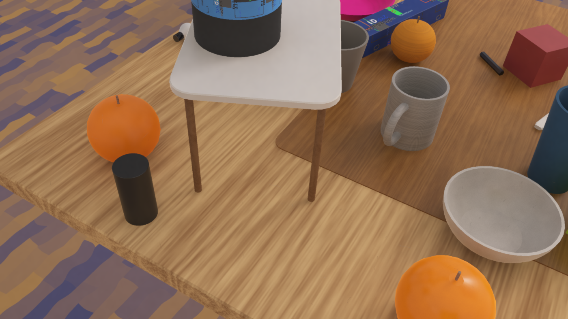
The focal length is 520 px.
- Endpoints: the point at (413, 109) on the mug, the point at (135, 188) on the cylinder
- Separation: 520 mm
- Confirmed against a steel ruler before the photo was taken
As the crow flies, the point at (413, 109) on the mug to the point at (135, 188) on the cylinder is 520 mm.
